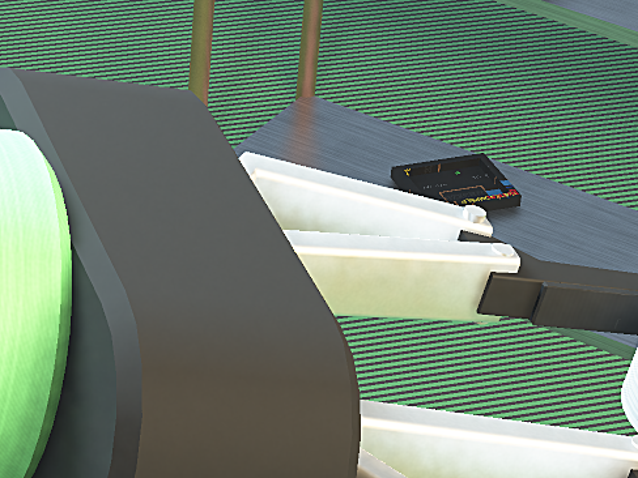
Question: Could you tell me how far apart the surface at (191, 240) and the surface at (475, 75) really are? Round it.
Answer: Around 242 centimeters

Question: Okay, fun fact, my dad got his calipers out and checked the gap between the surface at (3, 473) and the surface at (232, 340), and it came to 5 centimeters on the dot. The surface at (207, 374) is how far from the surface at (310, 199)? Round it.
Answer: Around 13 centimeters

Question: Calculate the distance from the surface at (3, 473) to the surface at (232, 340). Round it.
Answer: 5 centimeters

